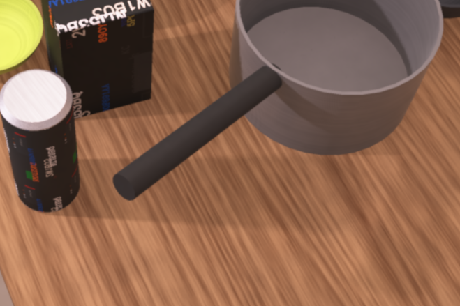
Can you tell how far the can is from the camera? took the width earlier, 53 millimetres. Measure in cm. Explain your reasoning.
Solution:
Actual size = 5.3 cm (as stated)
Edge pixels: (7, 146), (75, 135)
Size in the image = √((75 − 7)² + (146 − 135)²) = 69 px
Focal length ≈ 950 px
Depth = focal length × actual size ÷ size in the image = 950 × 5.3 ÷ 69 = 73.0 cm
